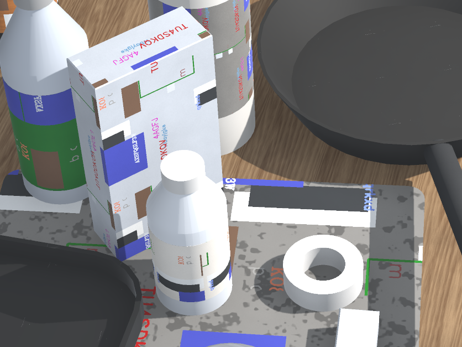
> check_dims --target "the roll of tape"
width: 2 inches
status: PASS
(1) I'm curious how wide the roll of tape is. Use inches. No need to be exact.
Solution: 2
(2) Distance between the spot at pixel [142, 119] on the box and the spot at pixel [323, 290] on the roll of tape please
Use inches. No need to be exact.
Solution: 6
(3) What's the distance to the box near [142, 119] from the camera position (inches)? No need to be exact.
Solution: 39
